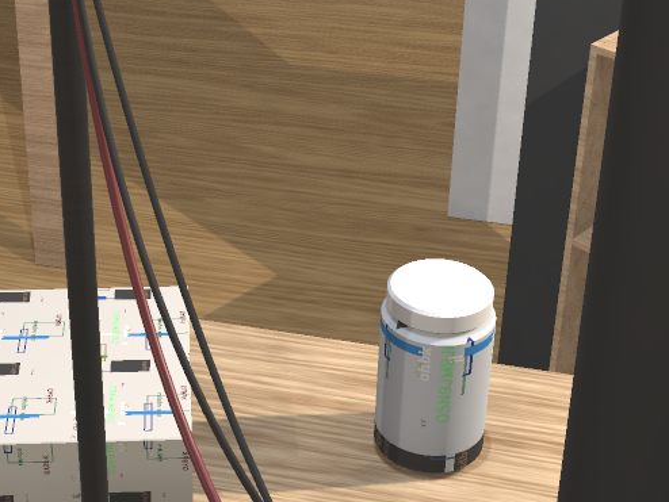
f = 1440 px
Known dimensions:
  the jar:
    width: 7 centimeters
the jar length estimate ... 14 centimeters
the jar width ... 7 centimeters
